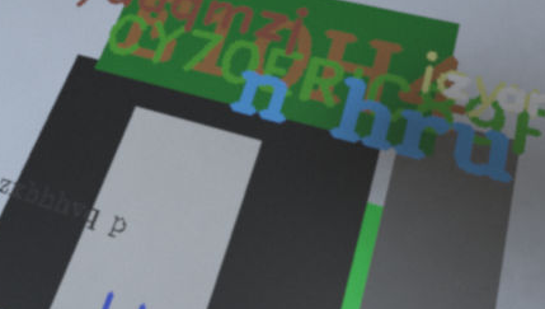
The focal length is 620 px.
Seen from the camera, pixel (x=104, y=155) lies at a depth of 18 cm.
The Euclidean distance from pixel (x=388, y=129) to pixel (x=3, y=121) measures 12 cm.
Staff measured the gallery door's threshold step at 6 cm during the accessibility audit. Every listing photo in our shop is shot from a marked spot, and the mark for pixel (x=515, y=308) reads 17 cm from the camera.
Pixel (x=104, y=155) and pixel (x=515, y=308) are 12 cm apart.
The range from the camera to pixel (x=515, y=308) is 17 cm.
